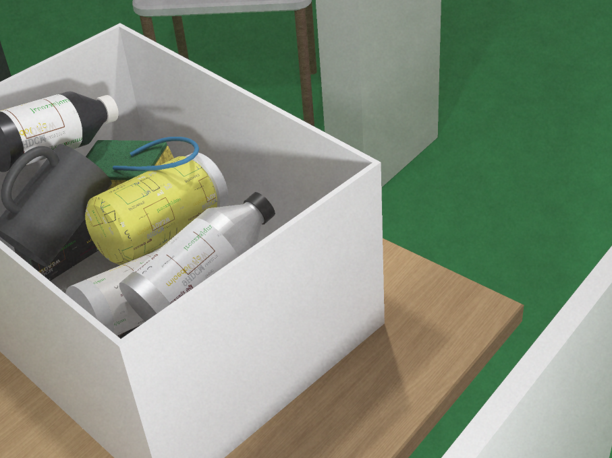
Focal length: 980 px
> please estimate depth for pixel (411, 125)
about 252.3 cm
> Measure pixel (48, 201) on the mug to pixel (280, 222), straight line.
about 25.1 cm
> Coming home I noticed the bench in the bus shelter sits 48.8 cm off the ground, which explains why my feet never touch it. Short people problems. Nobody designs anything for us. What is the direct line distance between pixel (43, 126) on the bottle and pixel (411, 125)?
about 161.7 cm
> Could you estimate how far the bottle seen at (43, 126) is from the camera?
about 100.9 cm
